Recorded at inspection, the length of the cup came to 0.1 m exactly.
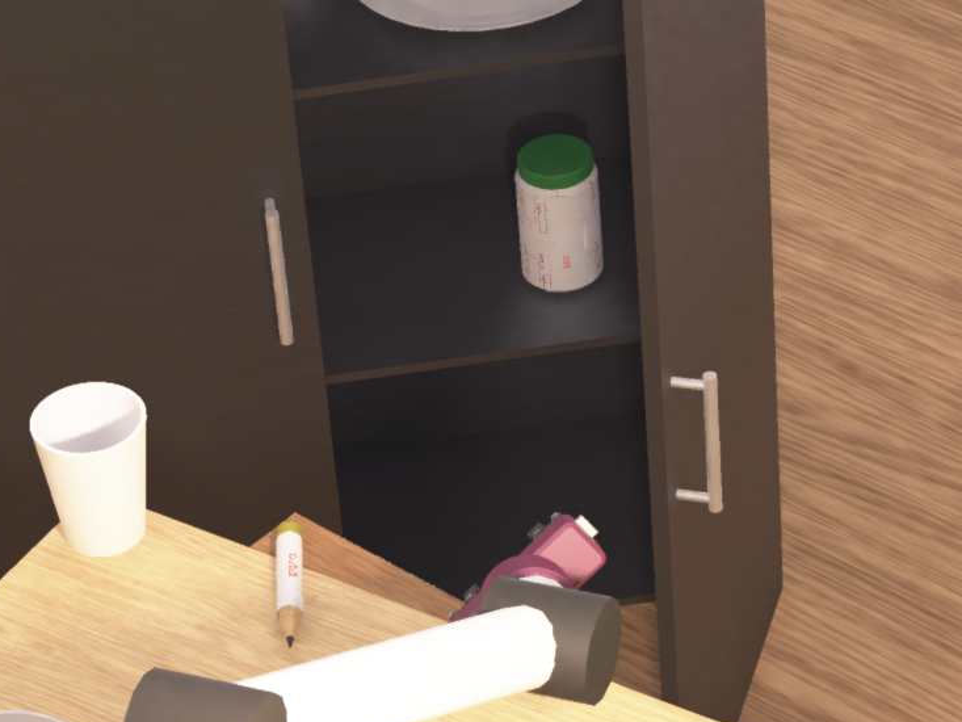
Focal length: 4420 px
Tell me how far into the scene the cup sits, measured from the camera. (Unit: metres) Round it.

2.5

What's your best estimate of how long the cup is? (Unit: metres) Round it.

0.1

